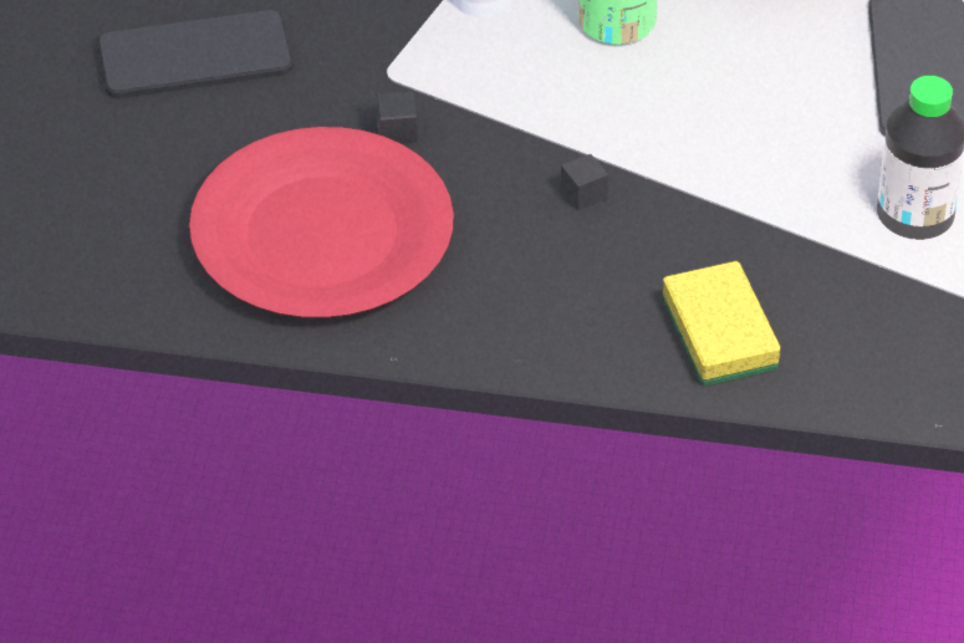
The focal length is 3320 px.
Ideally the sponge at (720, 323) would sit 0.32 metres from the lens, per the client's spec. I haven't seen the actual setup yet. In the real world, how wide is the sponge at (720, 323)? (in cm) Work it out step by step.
Depth ≈ 239.2 cm
Edge pixels: (682, 340), (759, 305)
Apparent size = √((759 - 682)² + (340 - 305)²) = 85 px
Physical size = depth · apparent size / focal length = 239.2 · 85 / 3320 = 6.1 cm
